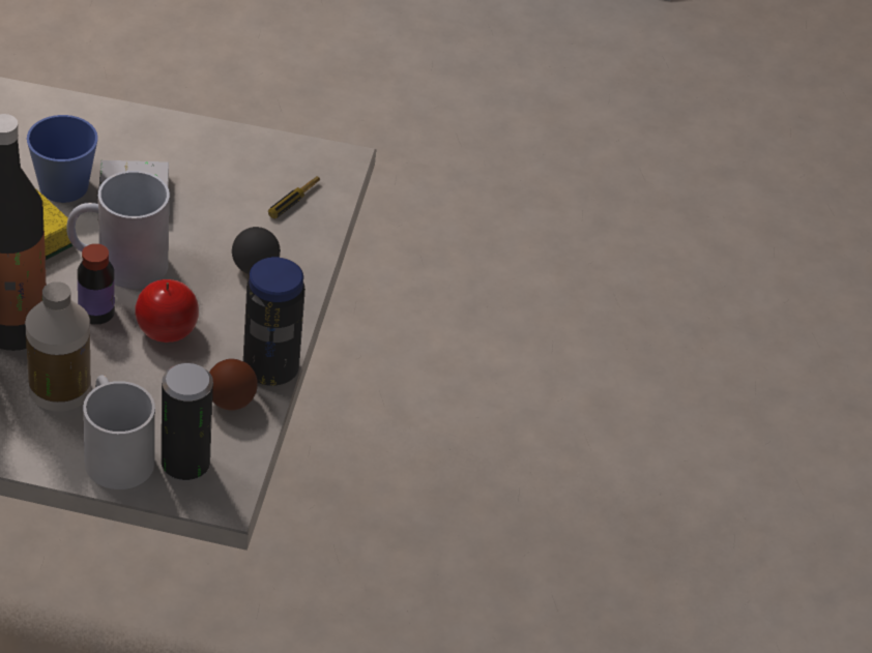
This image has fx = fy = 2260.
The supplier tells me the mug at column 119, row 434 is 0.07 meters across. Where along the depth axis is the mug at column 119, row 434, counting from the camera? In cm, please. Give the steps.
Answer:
Actual span ≈ 7.0 cm (your figure)
Edge pixels: (84, 432), (154, 432)
Span in pixels = 154 − 84 = 70 px
Depth = focal length × actual span / span in pixels = 2260 × 7.0 / 70 = 226.0 cm
